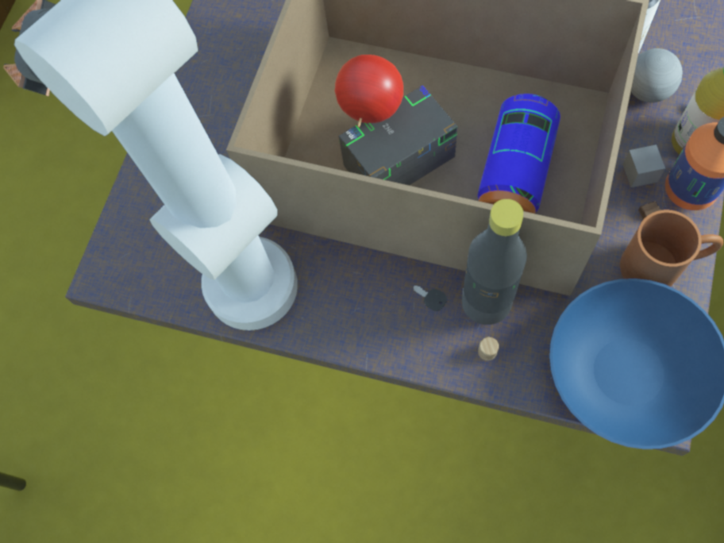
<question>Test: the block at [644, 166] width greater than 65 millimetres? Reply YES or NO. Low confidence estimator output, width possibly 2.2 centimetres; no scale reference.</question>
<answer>NO</answer>
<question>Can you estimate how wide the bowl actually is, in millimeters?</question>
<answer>193</answer>
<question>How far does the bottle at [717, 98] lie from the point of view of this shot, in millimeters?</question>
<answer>888</answer>
